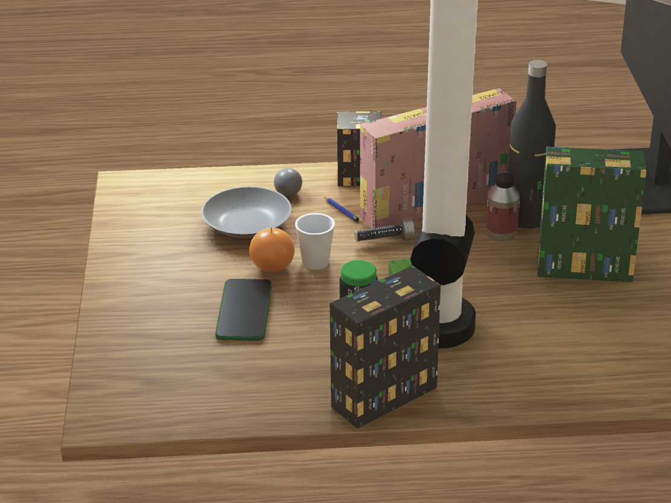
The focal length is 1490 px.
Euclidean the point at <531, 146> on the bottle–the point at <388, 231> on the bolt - 0.28 metres
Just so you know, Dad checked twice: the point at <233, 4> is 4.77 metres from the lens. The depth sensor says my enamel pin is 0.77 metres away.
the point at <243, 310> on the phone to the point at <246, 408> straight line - 0.23 metres
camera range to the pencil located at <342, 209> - 2.56 metres
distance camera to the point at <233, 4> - 4.77 metres
